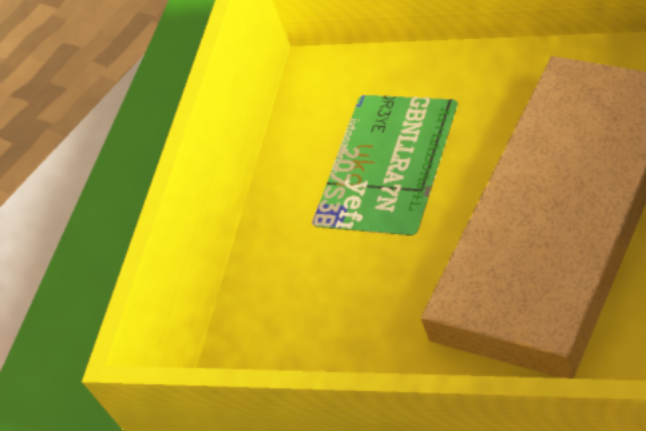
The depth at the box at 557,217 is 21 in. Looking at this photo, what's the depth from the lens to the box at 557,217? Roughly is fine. 21 in.
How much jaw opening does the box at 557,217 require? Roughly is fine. About 3 in.
